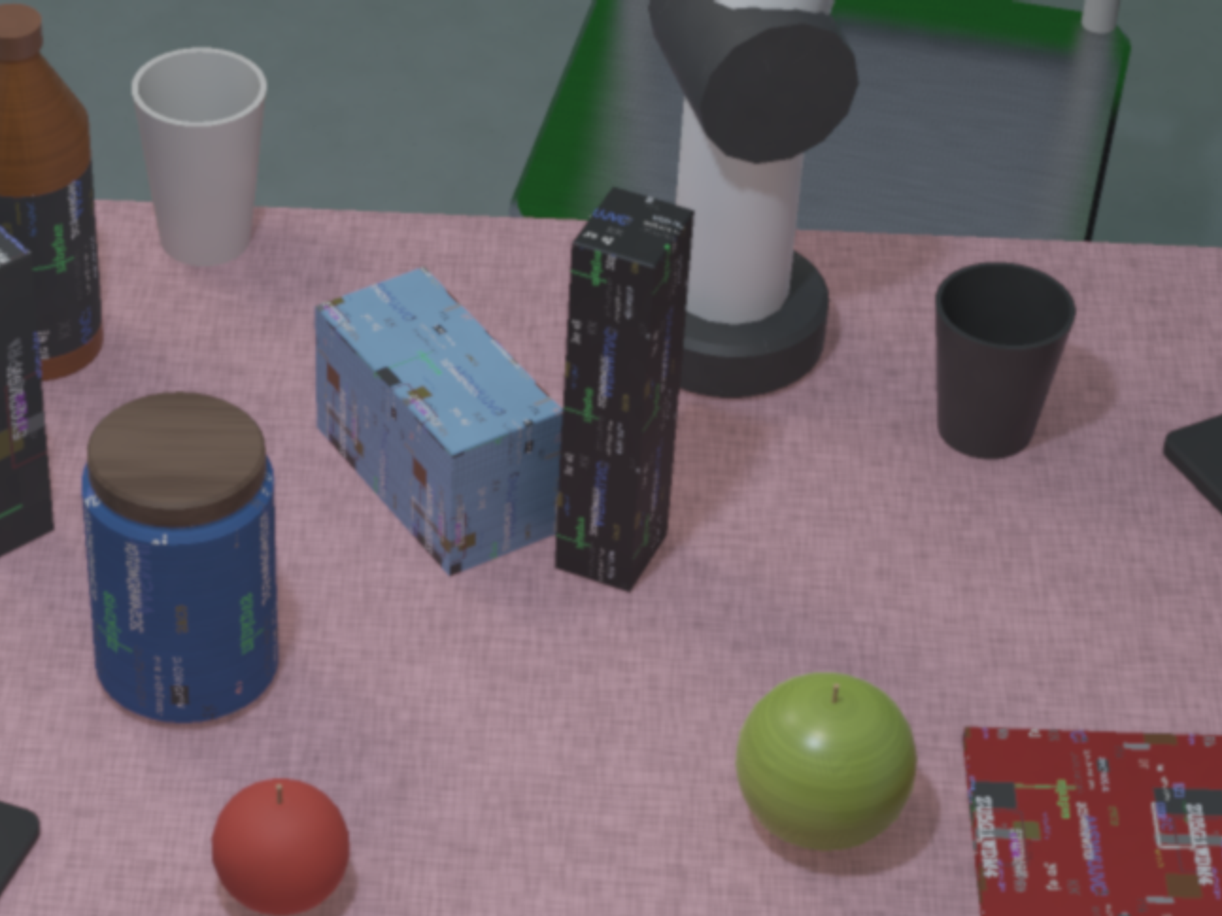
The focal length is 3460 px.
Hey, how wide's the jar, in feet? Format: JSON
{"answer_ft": 0.3}

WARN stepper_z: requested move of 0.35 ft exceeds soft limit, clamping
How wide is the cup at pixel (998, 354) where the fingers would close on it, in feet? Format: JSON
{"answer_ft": 0.2}

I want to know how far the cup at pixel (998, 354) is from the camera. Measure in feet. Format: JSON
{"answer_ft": 5.6}

